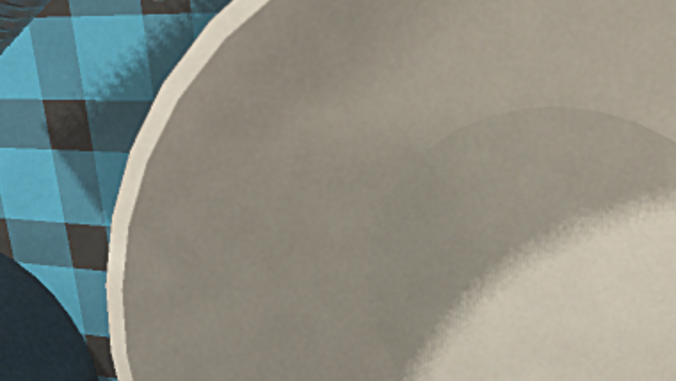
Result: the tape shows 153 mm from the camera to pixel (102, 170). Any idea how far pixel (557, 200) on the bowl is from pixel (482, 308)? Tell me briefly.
27 mm
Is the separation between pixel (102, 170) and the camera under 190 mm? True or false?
True
